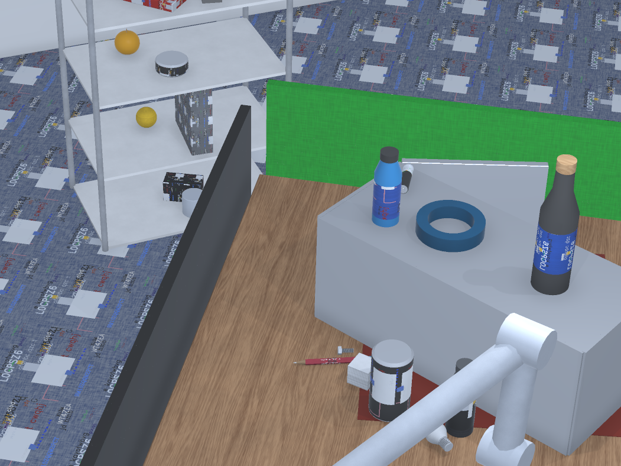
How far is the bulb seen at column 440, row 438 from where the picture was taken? I'd estimate 2.47 m.
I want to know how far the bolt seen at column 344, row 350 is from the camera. I'd estimate 2.66 m.
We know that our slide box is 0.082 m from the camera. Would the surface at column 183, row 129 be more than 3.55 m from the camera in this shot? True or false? True
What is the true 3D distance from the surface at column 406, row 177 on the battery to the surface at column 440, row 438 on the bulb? Approximately 0.47 m.
